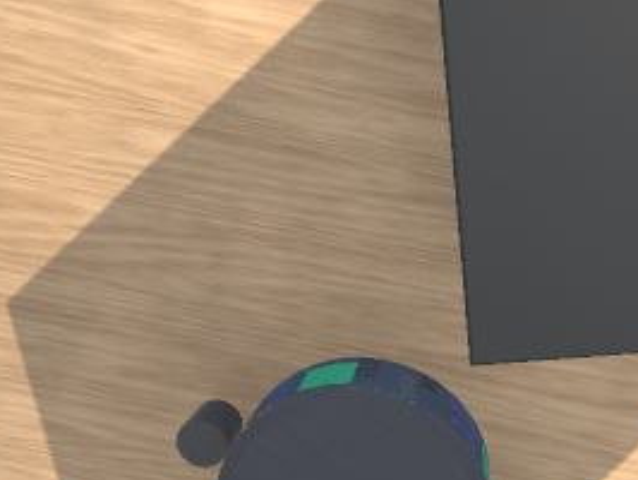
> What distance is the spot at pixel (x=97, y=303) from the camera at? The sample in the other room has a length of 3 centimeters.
26 centimeters
